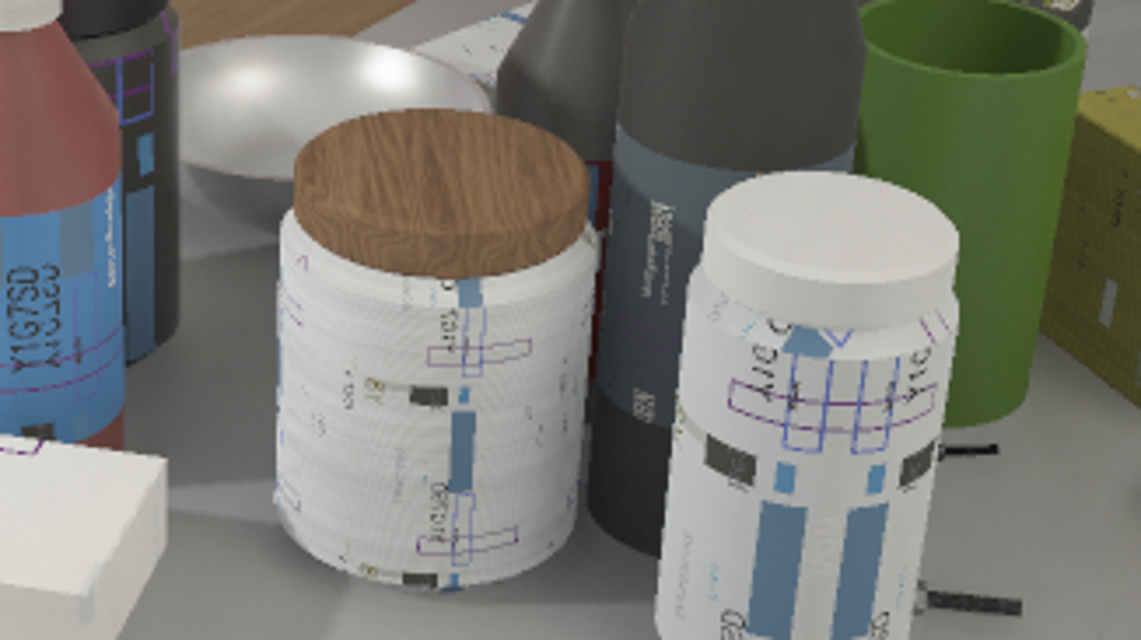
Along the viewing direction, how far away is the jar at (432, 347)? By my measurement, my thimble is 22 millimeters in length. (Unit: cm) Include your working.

True size: about 12.6 cm
Edge pixels: (428, 592), (443, 110)
Size in pixels = sqrt((443 - 428)^2 + (592 - 110)^2) = 482 px
Focal length: about 2530 px
Depth = focal length * true size / size in pixels = 2530 * 12.6 / 482 = 66.1 cm
